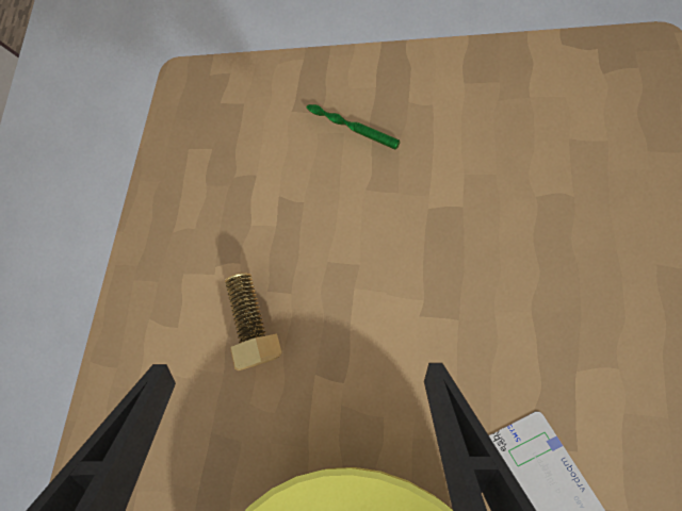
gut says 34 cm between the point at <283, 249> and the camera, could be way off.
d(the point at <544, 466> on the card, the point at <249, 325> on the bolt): 20 cm.
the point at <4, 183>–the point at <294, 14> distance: 34 cm.
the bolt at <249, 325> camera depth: 23 cm.
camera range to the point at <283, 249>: 26 cm.
